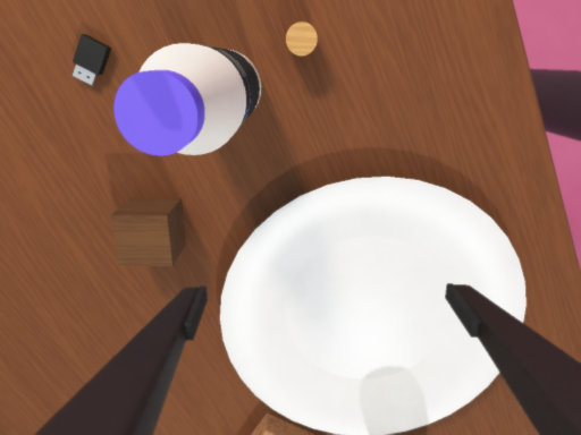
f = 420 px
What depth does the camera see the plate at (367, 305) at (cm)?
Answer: 35.6 cm
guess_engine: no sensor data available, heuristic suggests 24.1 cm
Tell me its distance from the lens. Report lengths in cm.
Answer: 35.6 cm
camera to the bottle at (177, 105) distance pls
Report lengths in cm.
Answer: 14.8 cm
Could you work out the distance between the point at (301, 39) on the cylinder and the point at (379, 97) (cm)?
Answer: 7.3 cm
